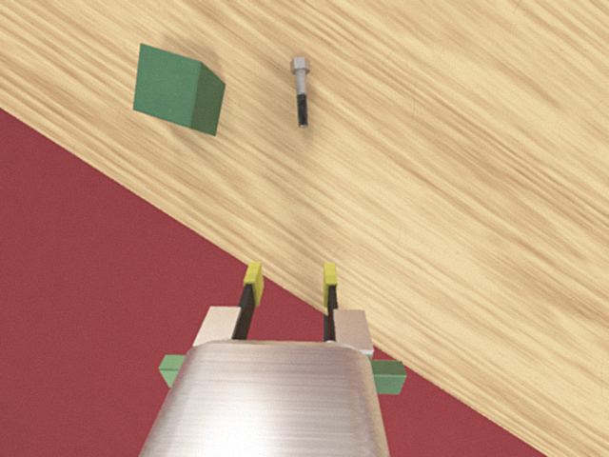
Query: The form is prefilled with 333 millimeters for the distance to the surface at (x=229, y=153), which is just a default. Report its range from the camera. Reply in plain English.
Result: Approximately 288 millimeters.
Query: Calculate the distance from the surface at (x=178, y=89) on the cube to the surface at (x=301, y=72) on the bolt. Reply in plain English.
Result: 122 millimeters or so.
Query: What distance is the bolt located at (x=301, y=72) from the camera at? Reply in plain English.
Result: It's roughly 249 millimeters from the lens.
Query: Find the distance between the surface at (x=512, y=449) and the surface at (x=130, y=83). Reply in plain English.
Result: Close to 1891 millimeters.
